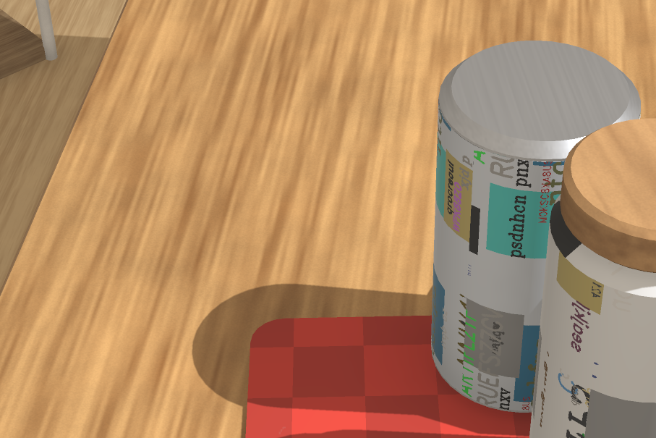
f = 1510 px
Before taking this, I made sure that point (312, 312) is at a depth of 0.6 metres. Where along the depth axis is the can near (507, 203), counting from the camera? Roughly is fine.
0.49 metres from the camera.
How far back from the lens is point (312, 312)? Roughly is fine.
That's 0.6 metres.
